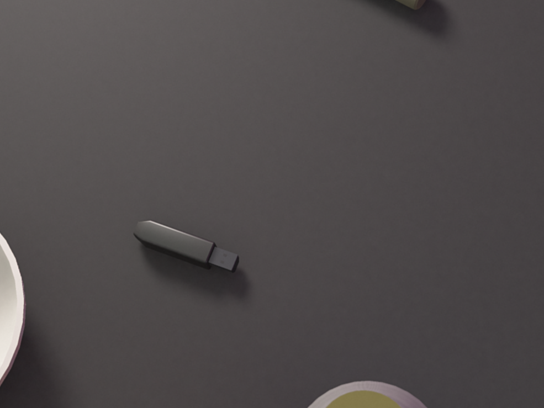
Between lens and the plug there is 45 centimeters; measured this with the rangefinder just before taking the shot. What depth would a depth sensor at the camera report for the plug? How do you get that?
Depth = 45.0 cm (as stated)
Answer: 45.0 cm
